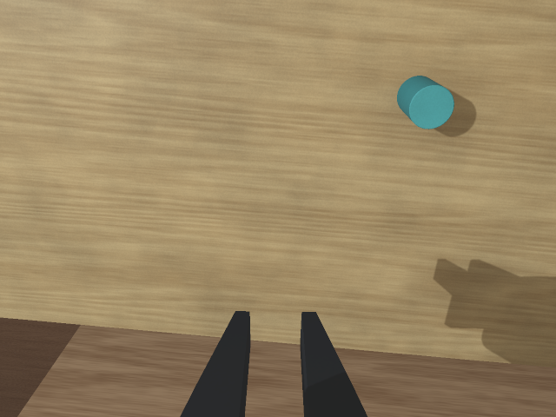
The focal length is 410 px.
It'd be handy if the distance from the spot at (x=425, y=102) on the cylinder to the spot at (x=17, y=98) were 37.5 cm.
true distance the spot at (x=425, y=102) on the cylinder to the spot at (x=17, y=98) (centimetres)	23.4
